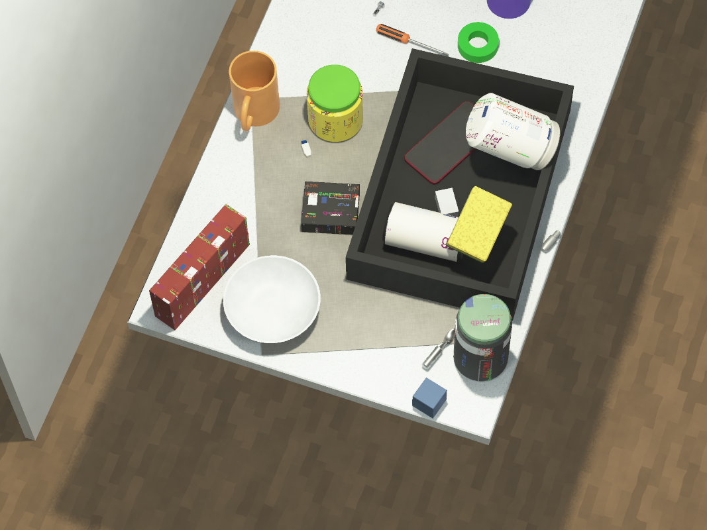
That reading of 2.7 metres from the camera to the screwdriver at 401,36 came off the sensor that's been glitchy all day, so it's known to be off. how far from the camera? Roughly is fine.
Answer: 3.4 metres
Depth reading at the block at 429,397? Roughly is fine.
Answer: 3.1 metres
